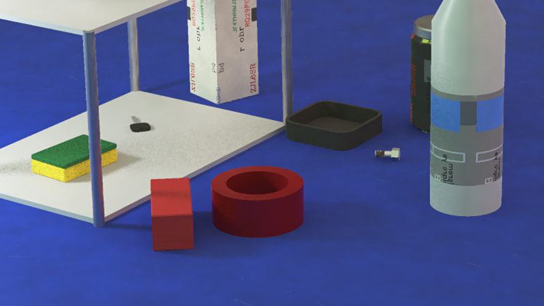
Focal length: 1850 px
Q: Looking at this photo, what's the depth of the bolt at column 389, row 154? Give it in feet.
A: 7.9 ft
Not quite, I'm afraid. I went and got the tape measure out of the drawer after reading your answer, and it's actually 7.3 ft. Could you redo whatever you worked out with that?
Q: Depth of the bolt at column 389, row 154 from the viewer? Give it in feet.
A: 7.3 ft
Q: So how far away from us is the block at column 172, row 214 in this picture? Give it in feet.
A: 6.5 ft
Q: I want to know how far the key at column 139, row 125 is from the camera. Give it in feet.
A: 7.7 ft
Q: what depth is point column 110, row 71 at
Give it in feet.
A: 8.4 ft
